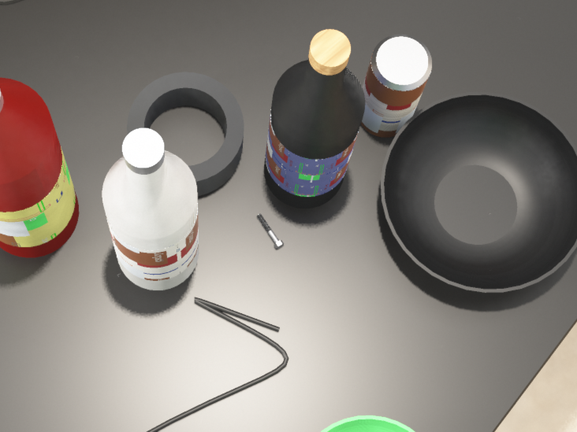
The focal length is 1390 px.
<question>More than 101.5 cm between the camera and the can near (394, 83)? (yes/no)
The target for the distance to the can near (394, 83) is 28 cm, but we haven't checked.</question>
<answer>Yes</answer>
